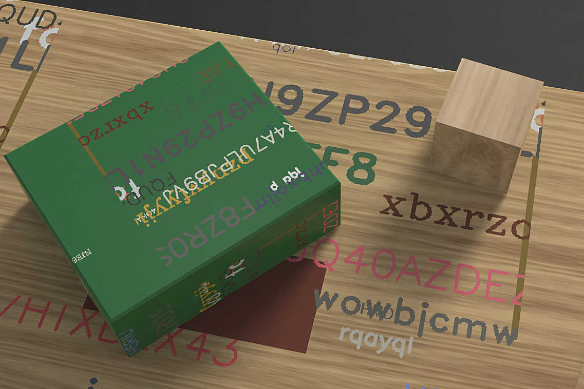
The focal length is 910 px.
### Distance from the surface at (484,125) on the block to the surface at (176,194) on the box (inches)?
4 inches.

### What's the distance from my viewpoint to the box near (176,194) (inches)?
11.1 inches.

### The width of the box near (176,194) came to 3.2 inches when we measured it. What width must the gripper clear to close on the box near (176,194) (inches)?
3.2 inches.

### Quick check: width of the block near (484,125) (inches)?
1.1 inches.

